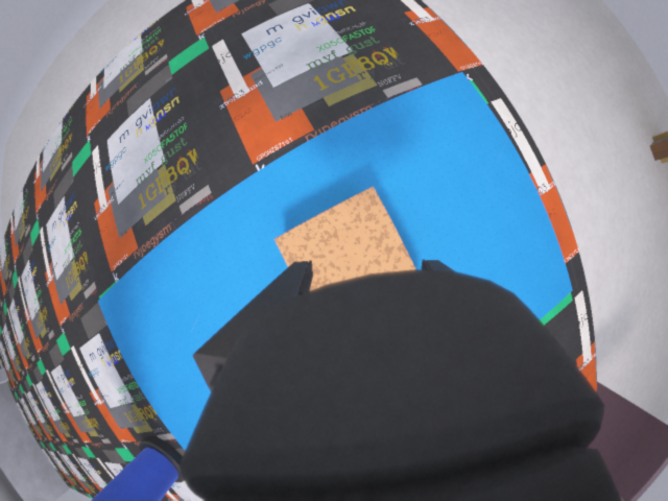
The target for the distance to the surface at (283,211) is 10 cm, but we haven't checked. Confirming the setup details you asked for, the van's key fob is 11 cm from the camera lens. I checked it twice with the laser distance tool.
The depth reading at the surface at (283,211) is 23.3 cm.
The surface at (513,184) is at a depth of 21.4 cm.
